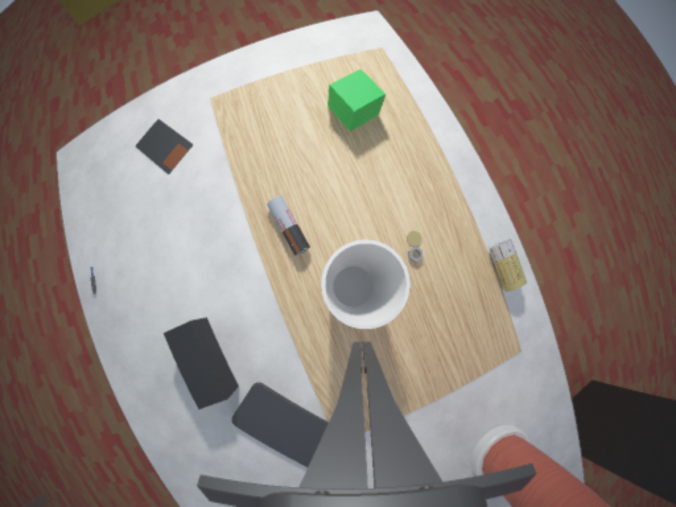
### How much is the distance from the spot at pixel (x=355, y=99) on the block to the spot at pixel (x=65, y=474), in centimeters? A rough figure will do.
220 cm

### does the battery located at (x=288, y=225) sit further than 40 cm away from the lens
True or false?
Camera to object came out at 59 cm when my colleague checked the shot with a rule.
true

